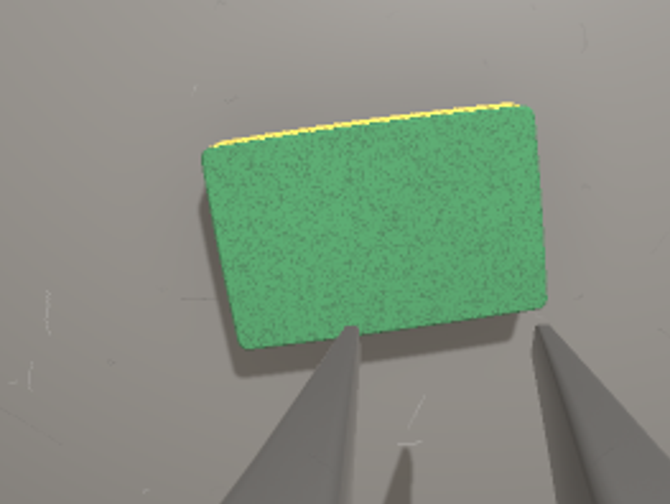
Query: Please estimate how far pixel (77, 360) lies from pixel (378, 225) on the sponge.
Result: ~14.2cm.
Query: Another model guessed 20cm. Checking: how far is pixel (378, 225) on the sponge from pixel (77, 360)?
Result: ~14.2cm.
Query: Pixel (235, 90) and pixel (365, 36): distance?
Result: ~5cm.
